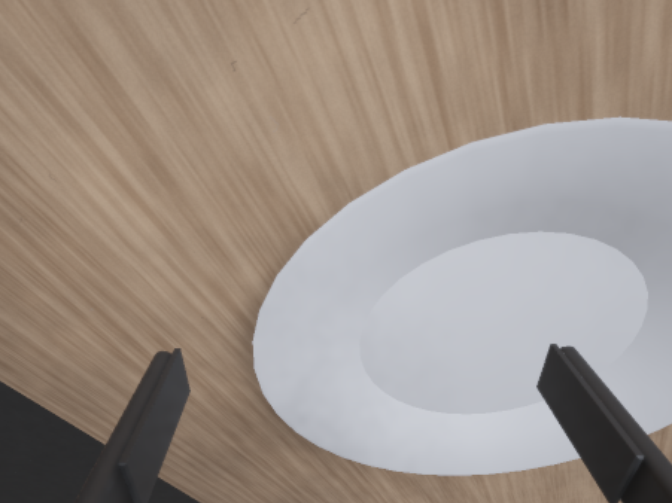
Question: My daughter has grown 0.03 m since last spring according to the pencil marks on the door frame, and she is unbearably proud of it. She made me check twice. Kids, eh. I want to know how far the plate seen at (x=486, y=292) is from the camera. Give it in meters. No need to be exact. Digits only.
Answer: 0.18

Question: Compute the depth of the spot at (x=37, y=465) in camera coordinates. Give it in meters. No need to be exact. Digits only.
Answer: 1.96

